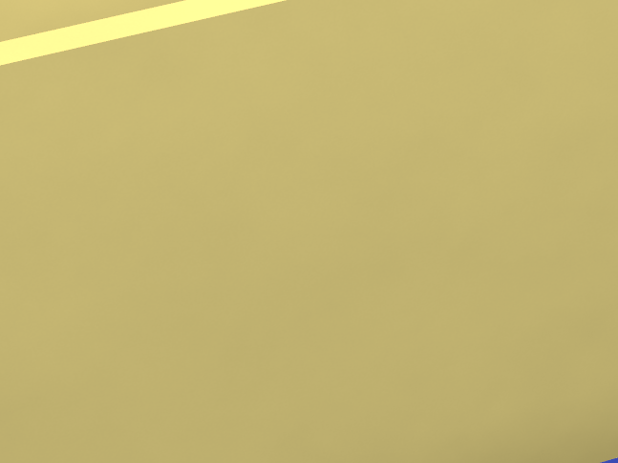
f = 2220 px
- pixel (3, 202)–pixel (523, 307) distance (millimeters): 184
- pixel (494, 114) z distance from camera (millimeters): 656
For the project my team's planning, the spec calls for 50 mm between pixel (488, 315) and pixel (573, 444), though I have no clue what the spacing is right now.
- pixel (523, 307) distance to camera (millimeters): 710
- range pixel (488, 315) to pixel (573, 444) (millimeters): 77
